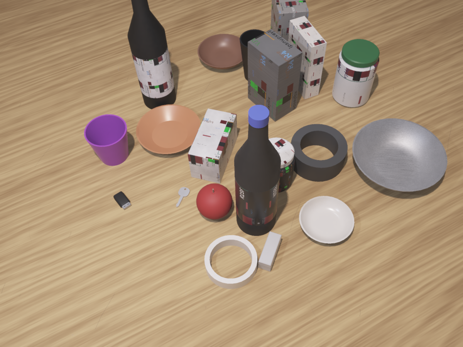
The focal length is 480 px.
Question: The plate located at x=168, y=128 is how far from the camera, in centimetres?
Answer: approximately 106.9 cm

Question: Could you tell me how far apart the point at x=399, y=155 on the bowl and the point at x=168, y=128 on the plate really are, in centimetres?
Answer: approximately 49.9 cm

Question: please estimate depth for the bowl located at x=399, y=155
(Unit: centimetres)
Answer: approximately 100.9 cm

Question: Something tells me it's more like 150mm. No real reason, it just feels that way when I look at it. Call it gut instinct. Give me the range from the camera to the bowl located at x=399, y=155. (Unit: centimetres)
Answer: approximately 100.9 cm

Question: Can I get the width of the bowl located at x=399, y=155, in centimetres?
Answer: approximately 18.4 cm

